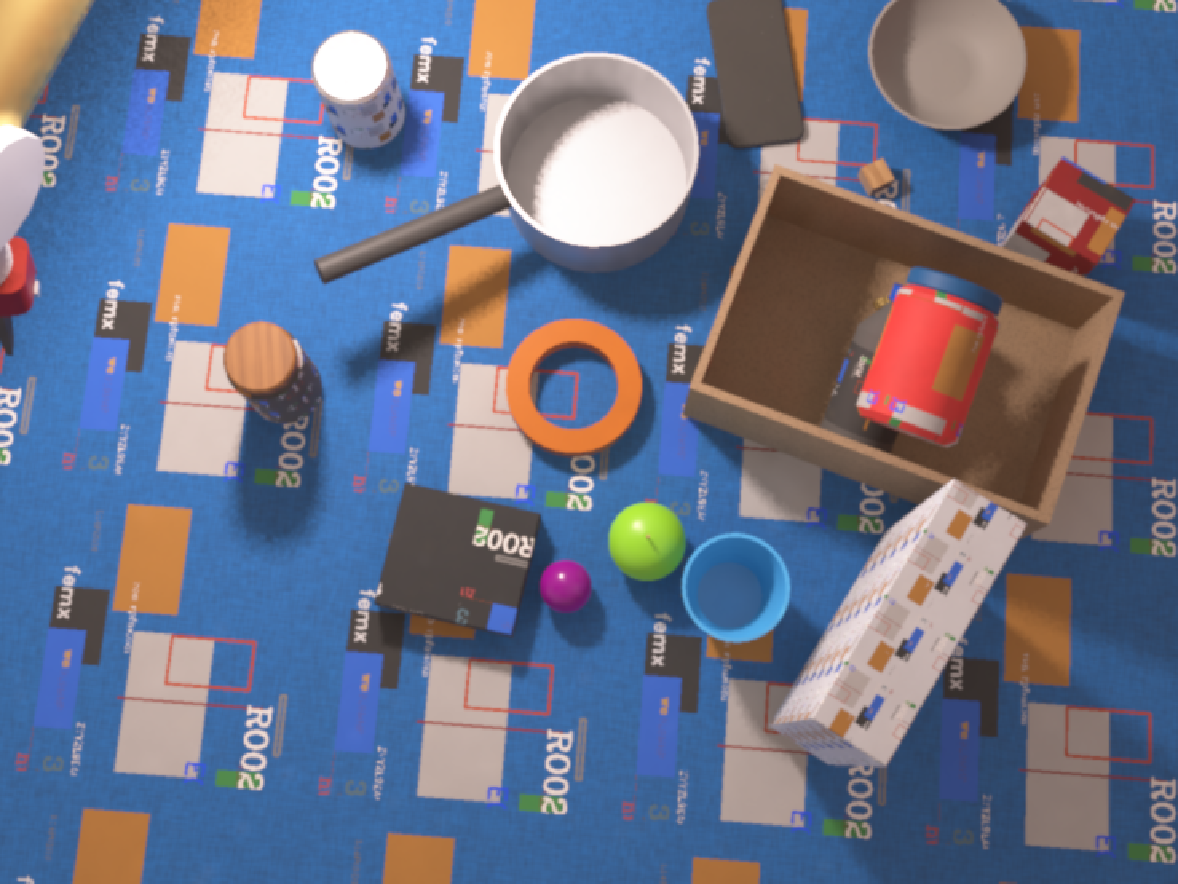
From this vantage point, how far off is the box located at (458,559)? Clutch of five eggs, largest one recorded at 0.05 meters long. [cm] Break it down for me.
Physical size ≈ 11.5 cm
Opposite edges: (390, 544), (527, 575)
Size in pixels = √((527 − 390)² + (575 − 544)²) = 140 px
Focal length ≈ 1850 px
Depth = focal length × physical size ÷ size in pixels = 1850 × 11.5 ÷ 140 = 152.0 cm
